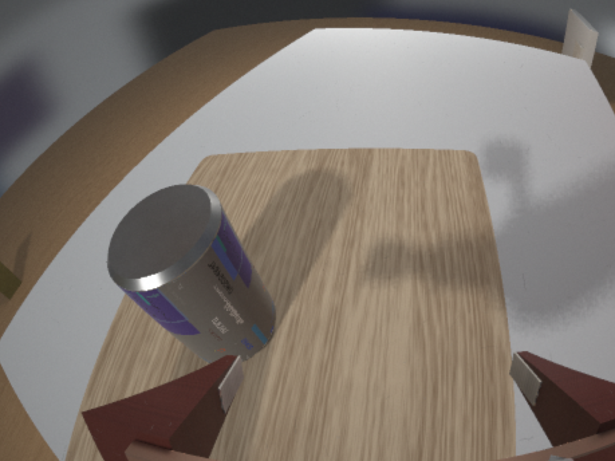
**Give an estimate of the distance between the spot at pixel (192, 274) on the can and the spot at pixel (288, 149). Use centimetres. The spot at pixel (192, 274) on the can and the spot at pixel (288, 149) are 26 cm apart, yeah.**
Taking depth into account, the spot at pixel (192, 274) on the can and the spot at pixel (288, 149) are 26 cm apart.

